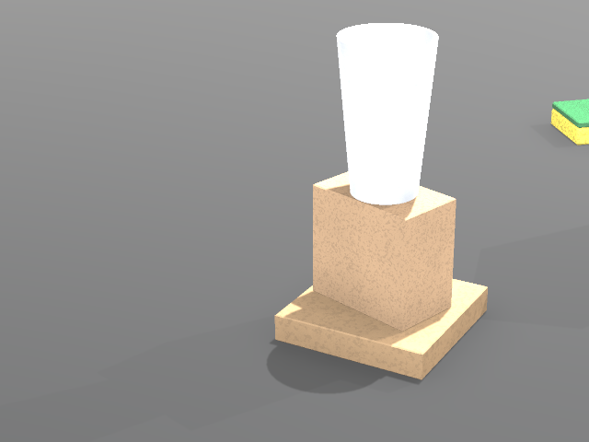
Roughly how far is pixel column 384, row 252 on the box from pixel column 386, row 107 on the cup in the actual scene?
about 0.101 meters
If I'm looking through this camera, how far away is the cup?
about 0.821 meters
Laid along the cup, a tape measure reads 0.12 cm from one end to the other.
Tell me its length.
About 0.122 meters, going by the photo. Is 0.12 cm a typo?
